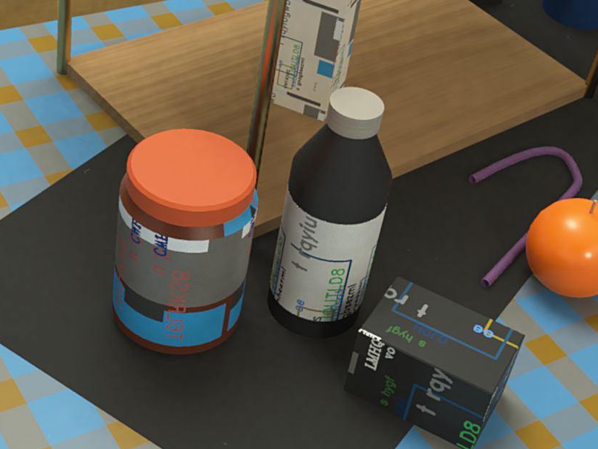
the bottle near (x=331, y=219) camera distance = 66 centimeters
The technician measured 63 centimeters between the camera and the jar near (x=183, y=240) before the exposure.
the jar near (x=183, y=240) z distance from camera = 63 centimeters
